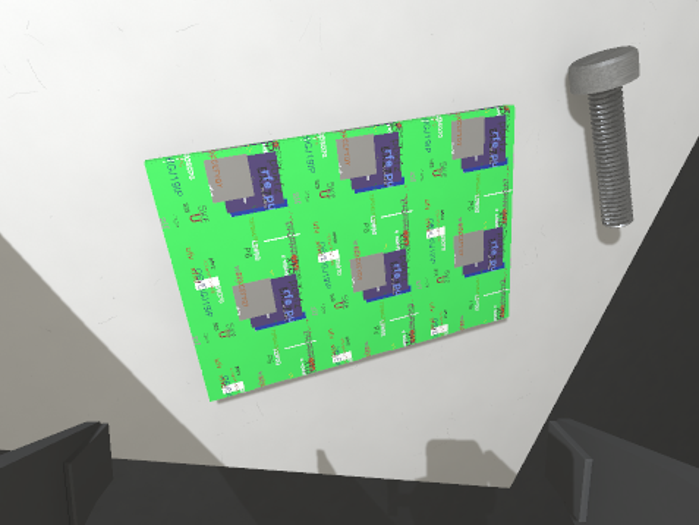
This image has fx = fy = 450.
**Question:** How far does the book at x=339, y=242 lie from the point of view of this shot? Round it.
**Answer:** Around 11 inches.

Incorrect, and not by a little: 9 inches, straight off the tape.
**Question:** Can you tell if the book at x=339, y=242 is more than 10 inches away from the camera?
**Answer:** No.

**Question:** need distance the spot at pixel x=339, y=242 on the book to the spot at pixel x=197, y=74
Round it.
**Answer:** Around 4 inches.

